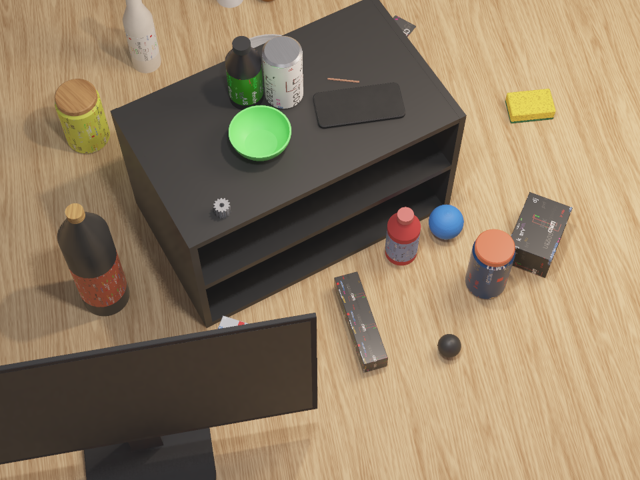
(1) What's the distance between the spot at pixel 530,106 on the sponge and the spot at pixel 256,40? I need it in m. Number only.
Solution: 0.57
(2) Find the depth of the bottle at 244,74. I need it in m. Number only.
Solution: 1.86
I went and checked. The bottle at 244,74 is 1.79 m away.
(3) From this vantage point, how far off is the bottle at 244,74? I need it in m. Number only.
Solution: 1.79
